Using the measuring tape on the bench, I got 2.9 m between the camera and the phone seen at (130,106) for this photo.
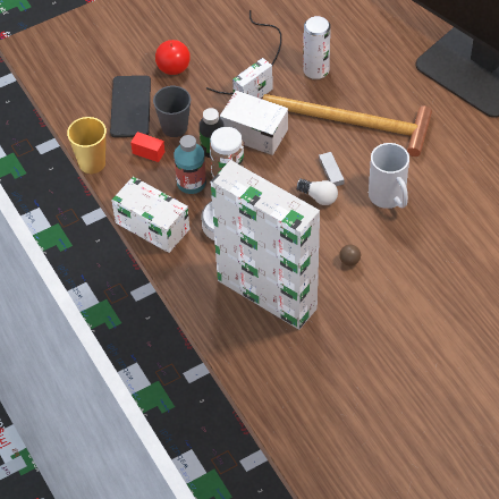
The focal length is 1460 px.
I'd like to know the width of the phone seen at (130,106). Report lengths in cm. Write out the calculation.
Depth = 290.0 cm (from the question)
Edges: (111, 105), (148, 106)
Size in pixels = sqrt((148 - 111)^2 + (106 - 105)^2) = 37 px
Physical size = depth * size in pixels / focal length = 290.0 * 37 / 1460 = 7.3 cm
